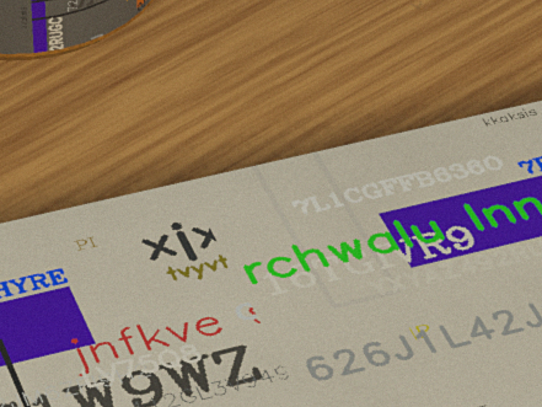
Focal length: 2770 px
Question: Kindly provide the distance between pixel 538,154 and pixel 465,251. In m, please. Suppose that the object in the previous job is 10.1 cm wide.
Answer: 0.029 m

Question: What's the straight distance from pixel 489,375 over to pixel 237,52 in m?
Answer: ~0.184 m

